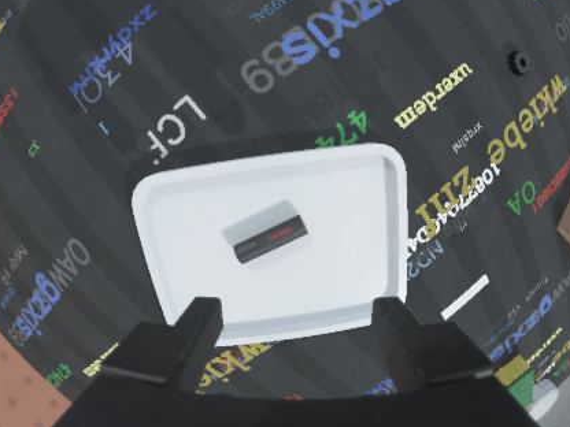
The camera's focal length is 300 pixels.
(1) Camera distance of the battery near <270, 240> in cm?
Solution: 19.6 centimeters.
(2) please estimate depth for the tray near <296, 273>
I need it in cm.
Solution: 21.9 centimeters.
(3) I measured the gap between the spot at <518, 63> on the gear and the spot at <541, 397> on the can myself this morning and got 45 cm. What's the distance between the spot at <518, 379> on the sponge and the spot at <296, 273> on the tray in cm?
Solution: 31.1 centimeters.
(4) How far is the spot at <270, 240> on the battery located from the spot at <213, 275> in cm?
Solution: 5.6 centimeters.
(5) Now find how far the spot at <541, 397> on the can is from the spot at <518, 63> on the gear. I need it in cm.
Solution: 45 centimeters.
